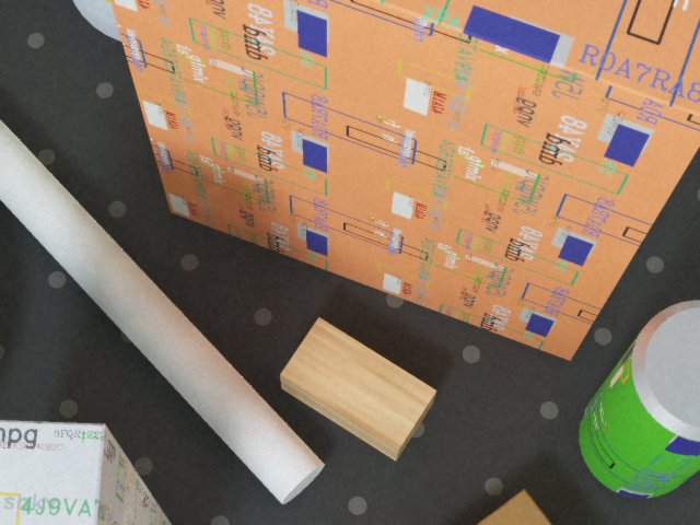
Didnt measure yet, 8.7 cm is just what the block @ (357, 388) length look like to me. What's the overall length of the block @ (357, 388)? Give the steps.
Distance ≈ 67.1 cm
Endpoints: (297, 350), (417, 426)
Size in pixels = √((417 − 297)² + (426 − 350)²) = 142 px
Focal length ≈ 1560 px
Real size = distance × size in pixels ÷ focal length = 67.1 × 142 ÷ 1560 = 6.1 cm
